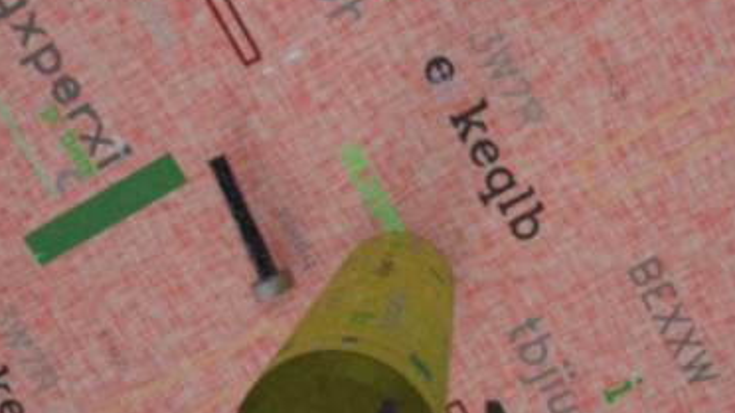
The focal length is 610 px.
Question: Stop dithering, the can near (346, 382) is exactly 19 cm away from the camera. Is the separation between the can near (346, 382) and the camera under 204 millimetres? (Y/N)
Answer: Y.

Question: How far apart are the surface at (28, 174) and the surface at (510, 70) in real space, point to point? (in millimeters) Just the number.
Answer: 287

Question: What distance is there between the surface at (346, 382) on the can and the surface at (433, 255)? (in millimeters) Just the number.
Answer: 147

